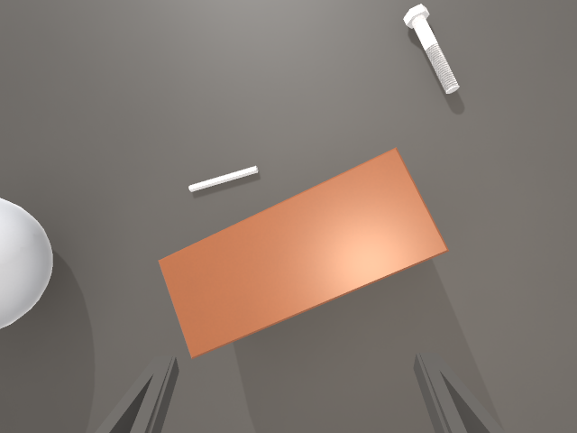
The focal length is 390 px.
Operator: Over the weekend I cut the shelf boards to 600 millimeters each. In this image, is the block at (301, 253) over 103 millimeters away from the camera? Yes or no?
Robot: Yes.
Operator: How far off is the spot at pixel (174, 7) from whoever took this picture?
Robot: About 214 millimeters.
